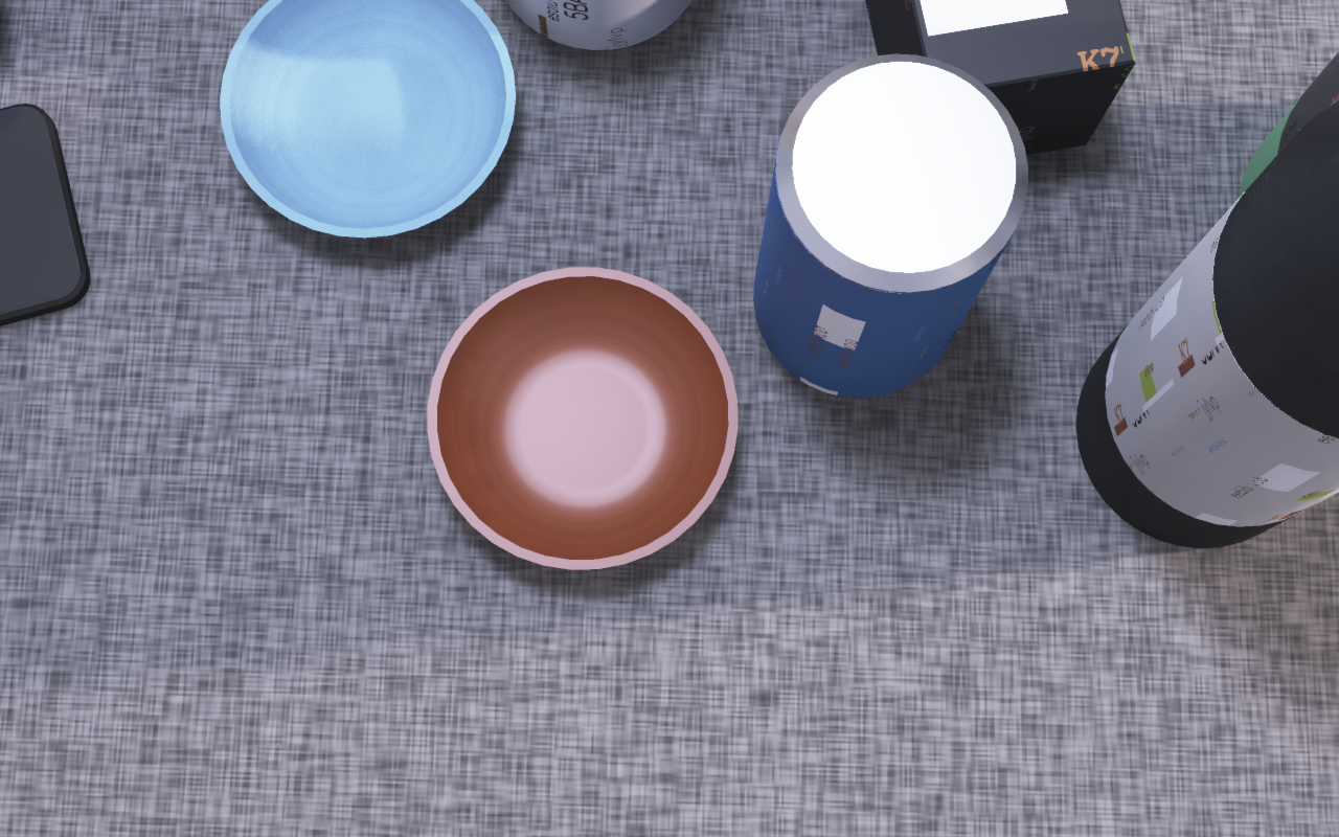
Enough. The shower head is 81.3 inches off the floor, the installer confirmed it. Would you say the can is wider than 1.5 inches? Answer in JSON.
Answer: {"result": true}
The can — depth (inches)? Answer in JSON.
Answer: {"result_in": 19.1}
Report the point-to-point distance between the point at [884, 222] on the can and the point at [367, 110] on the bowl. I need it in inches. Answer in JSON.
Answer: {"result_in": 8.2}
